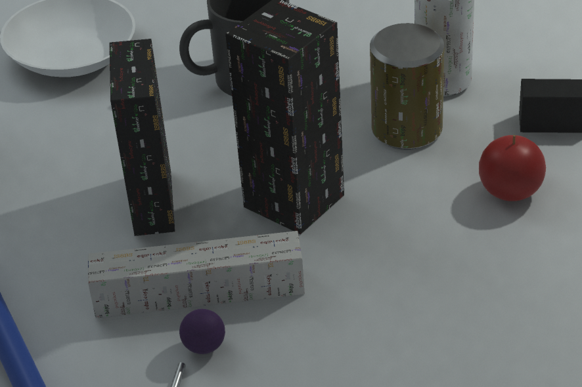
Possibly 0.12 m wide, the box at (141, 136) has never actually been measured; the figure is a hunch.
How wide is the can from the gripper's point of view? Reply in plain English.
Width-wise, the can comes in at 0.07 m.
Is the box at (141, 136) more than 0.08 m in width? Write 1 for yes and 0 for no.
0
